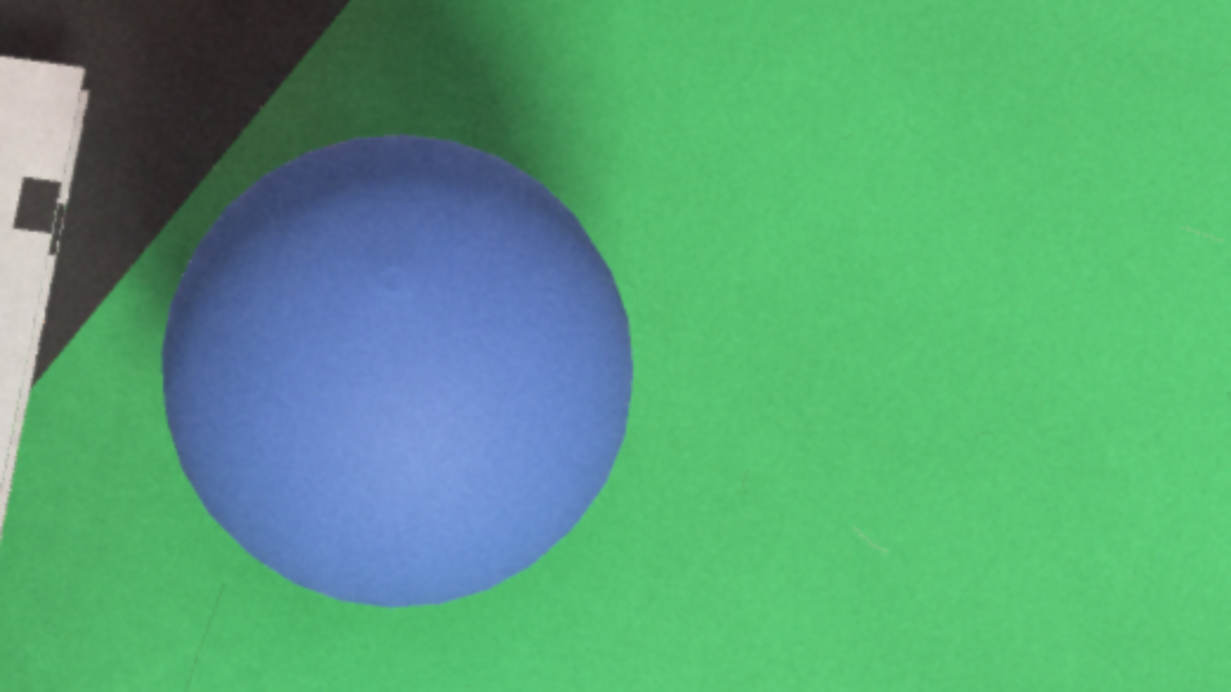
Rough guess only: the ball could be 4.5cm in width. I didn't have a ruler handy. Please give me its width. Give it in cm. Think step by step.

Distance ≈ 77.8 cm
Endpoints: (164, 370), (632, 370)
Span in pixels = 632 - 164 = 468 px
Focal length ≈ 5580 px
Actual span = distance × span in pixels / focal length = 77.8 × 468 / 5580 = 6.5 cm
